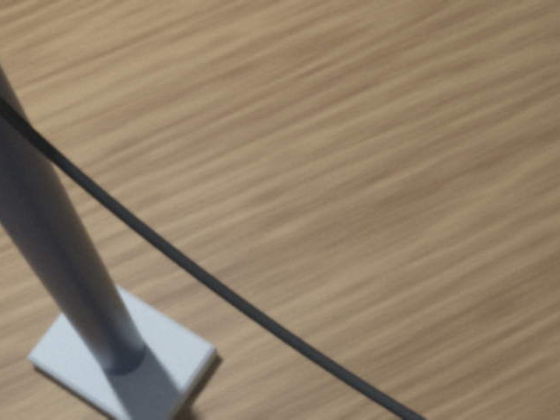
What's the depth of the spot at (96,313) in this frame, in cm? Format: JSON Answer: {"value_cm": 45.8}
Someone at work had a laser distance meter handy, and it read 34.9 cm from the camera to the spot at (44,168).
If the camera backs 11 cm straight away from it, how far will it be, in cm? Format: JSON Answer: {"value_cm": 45.9}
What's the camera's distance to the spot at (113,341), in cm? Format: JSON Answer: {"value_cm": 49.5}
